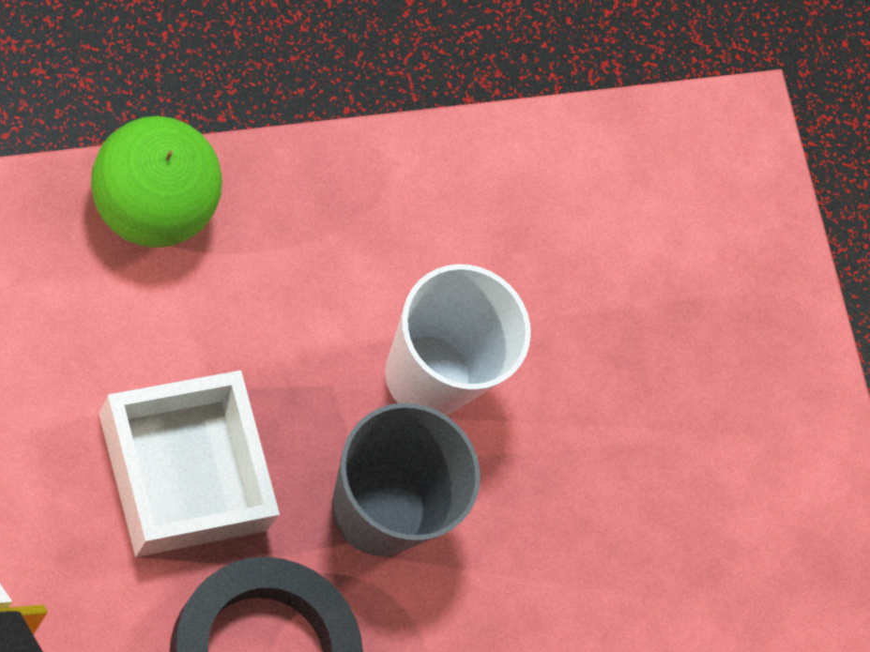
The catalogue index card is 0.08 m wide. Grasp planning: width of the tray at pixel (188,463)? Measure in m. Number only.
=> 0.09
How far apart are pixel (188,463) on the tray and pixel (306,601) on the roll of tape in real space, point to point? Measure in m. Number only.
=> 0.11
